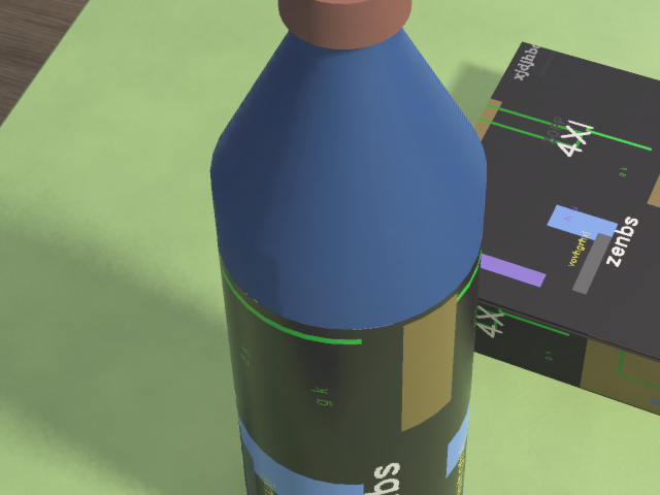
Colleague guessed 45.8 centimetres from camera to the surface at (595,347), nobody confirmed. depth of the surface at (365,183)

The surface at (365,183) sits about 36.9 centimetres away.

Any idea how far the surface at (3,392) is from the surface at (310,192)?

Somewhere around 21.2 centimetres.

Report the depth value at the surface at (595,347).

Somewhere near 52 centimetres.

